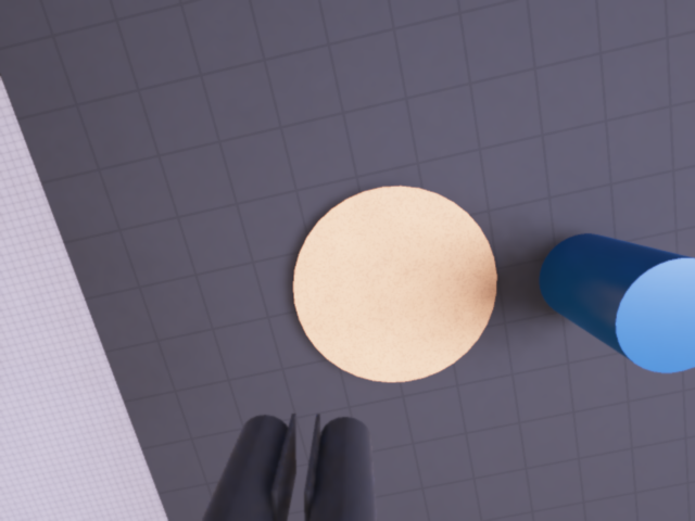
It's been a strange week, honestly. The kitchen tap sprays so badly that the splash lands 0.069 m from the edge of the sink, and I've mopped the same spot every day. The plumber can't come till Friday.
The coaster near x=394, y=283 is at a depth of 0.189 m.
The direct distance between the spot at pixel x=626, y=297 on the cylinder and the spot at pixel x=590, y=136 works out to 0.081 m.
